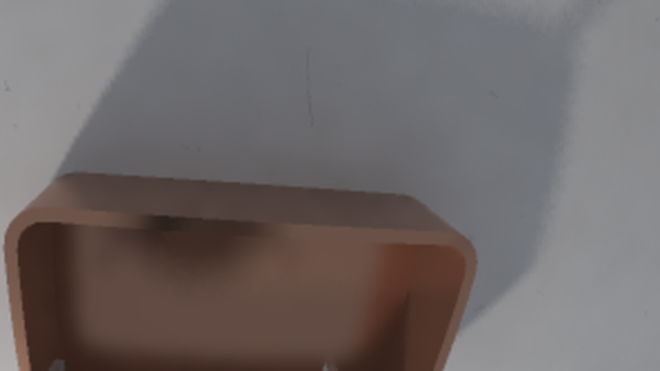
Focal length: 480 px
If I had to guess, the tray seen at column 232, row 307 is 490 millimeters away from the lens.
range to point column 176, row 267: 181 millimeters.
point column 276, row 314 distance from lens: 198 millimeters.
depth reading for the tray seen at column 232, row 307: 192 millimeters.
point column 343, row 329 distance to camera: 209 millimeters.
